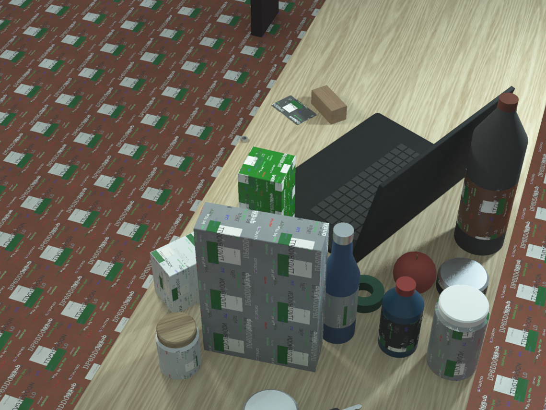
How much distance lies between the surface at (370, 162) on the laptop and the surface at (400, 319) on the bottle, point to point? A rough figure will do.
0.5 meters
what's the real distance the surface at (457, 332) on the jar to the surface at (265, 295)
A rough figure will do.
0.3 meters
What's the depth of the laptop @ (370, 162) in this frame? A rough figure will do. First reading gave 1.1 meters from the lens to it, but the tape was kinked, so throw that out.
1.8 meters
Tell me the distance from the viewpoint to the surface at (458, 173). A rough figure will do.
1.7 meters
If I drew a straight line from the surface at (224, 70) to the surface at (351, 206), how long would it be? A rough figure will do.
1.5 meters
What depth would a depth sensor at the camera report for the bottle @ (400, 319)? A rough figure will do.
1.4 meters
